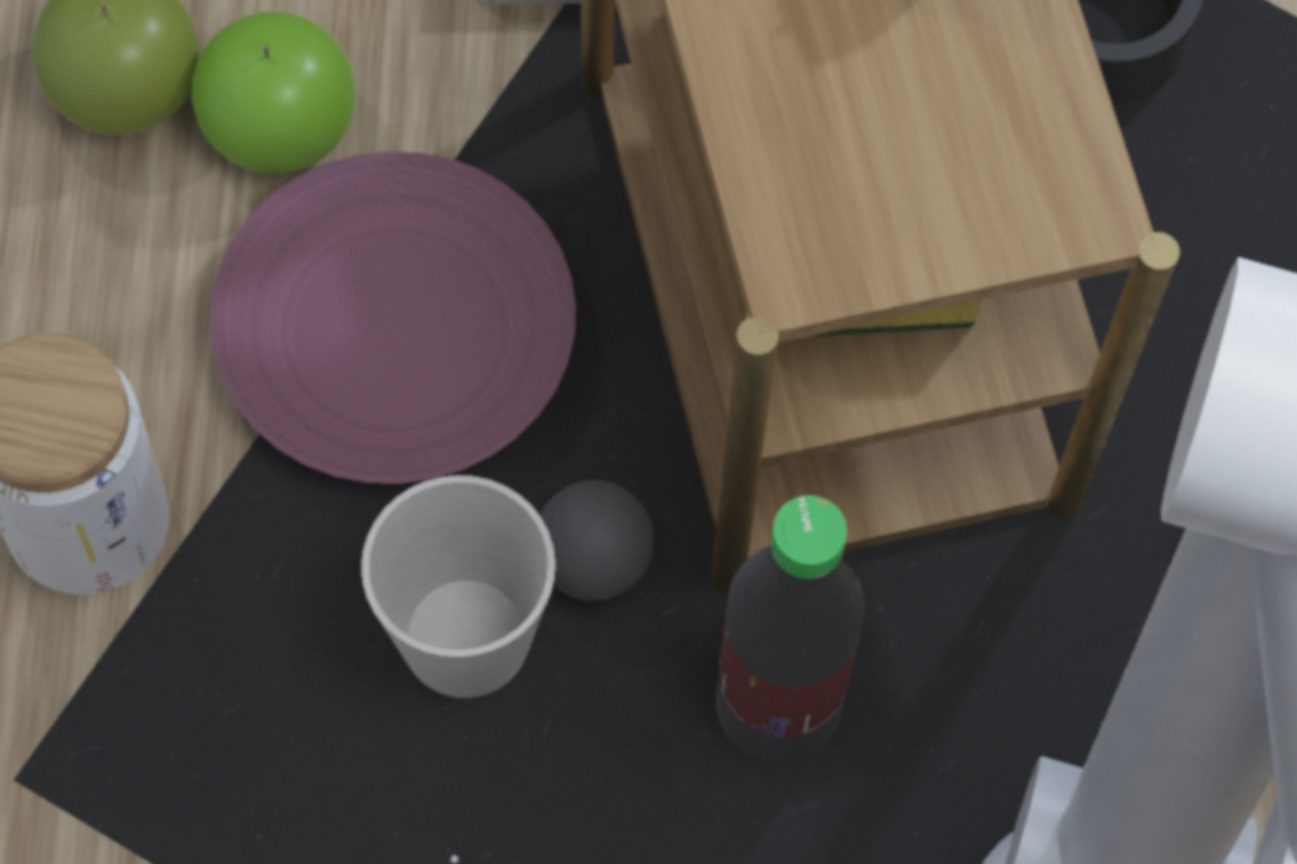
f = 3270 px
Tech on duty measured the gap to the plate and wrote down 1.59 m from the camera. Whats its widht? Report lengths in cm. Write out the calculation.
Distance ~ 159.0 cm (as stated)
Edge pixels: (212, 305), (573, 328)
Size in the image = sqrt((573 - 212)**2 + (328 - 305)**2) = 362 px
True size = distance * size in the image / focal length = 159.0 * 362 / 3270 = 17.6 cm
